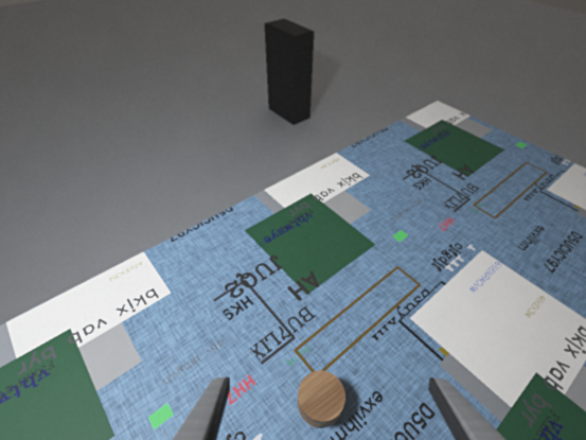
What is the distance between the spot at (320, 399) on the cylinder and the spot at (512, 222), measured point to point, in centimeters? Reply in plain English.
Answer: About 36.1 cm, straight-line.
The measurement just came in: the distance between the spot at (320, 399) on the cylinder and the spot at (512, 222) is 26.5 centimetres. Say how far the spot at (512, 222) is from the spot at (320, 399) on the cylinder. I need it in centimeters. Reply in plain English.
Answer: No need to estimate: it's 26.5 cm.
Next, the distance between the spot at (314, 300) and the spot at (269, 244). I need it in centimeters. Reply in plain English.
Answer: 7.1 cm
